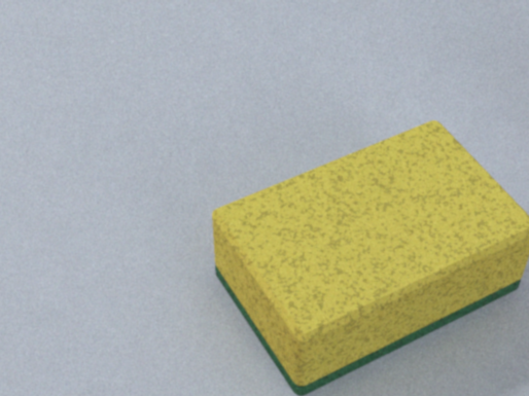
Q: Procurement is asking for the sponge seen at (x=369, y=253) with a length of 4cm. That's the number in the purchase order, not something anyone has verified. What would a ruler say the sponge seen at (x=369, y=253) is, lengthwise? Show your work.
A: Depth ≈ 36.2 cm
Opposite edges: (241, 311), (498, 183)
Span in the image = √((498 - 241)² + (311 - 183)²) = 287 px
Focal length ≈ 960 px
Real span = depth · span in the image / focal length = 36.2 · 287 / 960 = 10.8 cm
